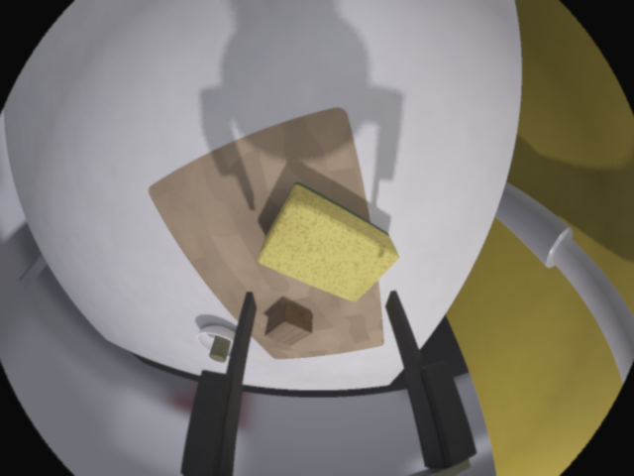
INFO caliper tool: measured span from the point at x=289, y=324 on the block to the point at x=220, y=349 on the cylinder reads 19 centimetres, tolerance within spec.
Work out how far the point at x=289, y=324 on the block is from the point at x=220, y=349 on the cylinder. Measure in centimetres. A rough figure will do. 19 centimetres.
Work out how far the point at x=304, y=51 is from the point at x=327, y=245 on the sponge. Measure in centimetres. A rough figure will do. 19 centimetres.
